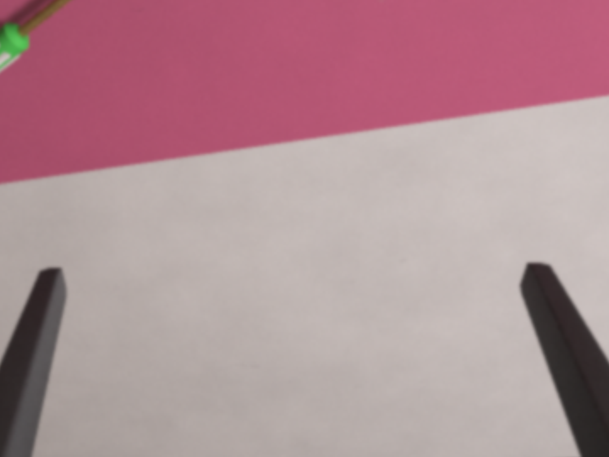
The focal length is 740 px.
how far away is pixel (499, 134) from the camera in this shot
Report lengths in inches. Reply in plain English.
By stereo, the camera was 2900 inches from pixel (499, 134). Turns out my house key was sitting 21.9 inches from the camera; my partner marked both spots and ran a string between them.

It looks closer to 17.1 inches, so I'd double-check that 2900 inches.

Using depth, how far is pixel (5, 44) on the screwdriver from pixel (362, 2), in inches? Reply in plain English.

It's about 7.1 inches.

